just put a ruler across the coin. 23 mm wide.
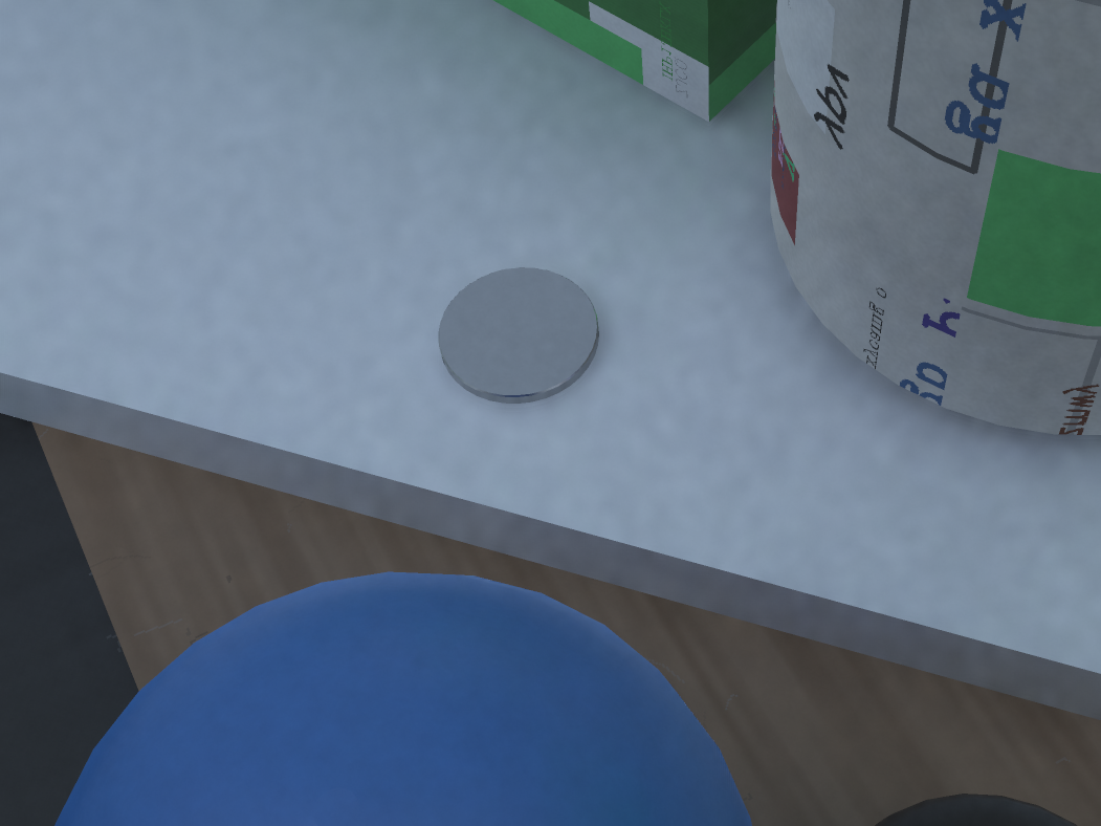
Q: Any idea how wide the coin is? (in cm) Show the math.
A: Actual size ≈ 2.3 cm (as stated)
Answer: 2.3 cm
